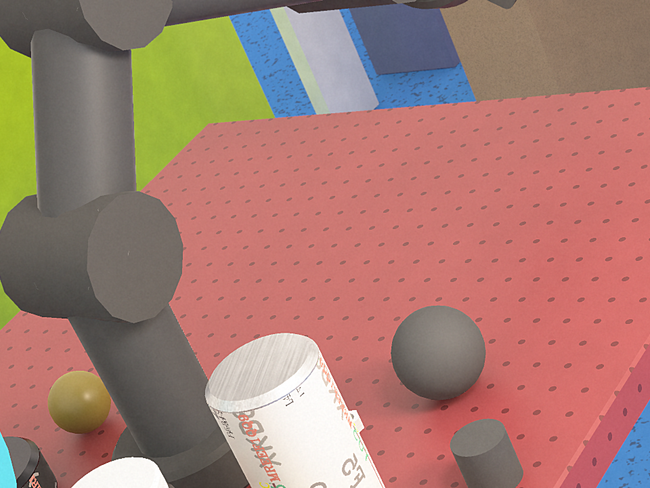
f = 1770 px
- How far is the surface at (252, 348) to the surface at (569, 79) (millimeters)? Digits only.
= 1480
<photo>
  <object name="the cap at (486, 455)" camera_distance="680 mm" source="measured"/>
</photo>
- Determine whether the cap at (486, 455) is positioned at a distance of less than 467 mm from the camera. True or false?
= False.
